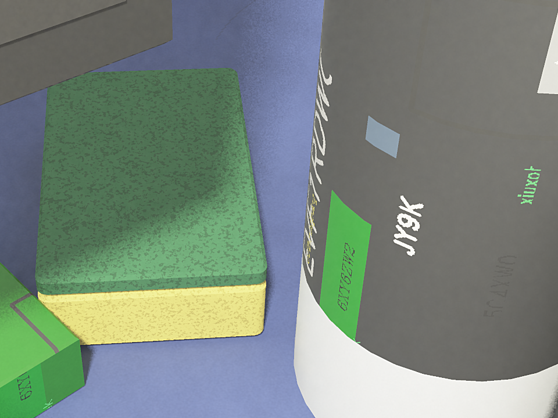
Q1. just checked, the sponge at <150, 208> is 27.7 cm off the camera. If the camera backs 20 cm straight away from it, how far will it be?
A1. 47.7 cm

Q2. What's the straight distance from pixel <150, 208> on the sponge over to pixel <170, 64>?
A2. 10.4 cm

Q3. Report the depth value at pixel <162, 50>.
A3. 37.5 cm

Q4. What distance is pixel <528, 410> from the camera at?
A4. 23.8 cm

